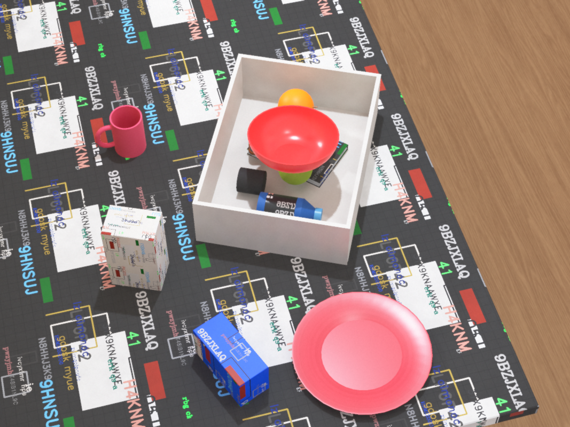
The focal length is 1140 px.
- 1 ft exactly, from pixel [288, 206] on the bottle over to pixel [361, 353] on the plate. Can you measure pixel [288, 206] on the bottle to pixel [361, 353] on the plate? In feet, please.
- That's given as 1 ft.
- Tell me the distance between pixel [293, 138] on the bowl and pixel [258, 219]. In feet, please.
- It comes to 0.7 ft.
